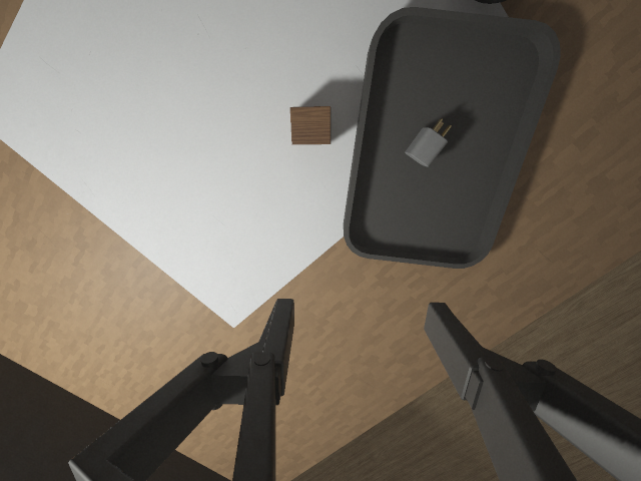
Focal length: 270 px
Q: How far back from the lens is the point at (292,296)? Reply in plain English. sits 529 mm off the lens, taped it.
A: It's 529 mm.
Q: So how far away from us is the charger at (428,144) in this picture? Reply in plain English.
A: 376 mm from the camera.
